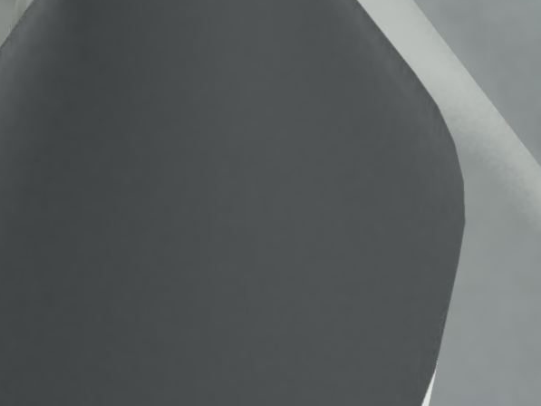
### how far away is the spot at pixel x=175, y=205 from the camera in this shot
23.8 cm

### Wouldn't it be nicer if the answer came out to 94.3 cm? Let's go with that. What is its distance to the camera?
23.8 cm

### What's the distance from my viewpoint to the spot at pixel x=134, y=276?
24.6 cm

